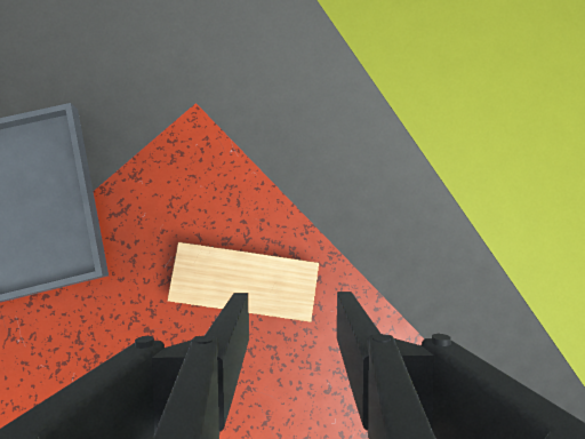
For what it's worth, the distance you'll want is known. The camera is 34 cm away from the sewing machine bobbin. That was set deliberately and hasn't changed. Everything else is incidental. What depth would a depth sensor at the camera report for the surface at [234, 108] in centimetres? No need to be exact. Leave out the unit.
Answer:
39
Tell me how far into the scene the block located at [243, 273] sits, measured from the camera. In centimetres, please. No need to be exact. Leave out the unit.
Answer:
34
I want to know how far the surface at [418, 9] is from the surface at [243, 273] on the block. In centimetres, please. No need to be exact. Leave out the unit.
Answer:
111
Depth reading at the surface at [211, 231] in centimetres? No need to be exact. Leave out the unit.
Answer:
37
